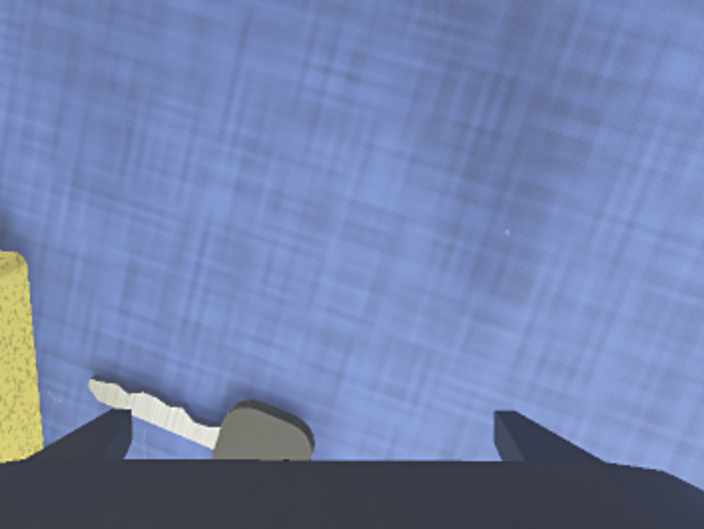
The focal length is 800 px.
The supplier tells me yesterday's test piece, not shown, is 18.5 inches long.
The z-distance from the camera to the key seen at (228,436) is 6.8 inches.
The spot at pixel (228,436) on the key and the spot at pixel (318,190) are 2.2 inches apart.
